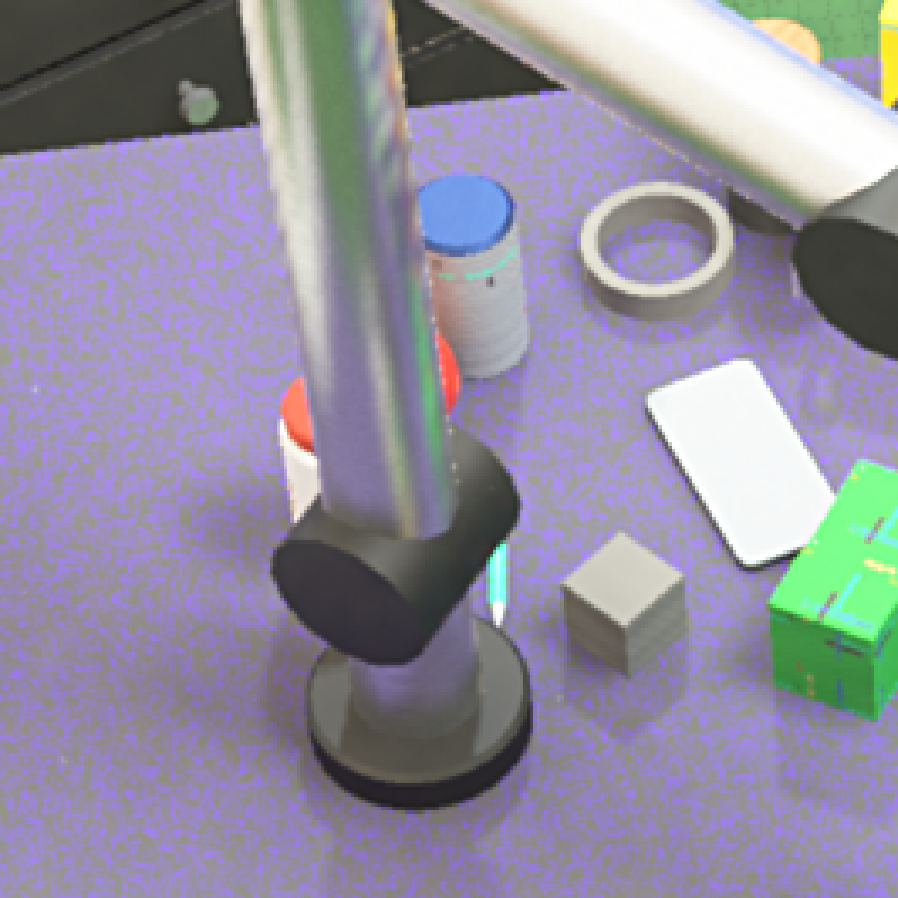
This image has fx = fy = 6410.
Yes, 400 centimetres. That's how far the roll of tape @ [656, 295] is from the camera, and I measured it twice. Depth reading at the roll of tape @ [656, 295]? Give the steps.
Distance from the camera ~ 400.0 cm (your figure)
There's nothing to calculate: the depth is 400.0 cm.
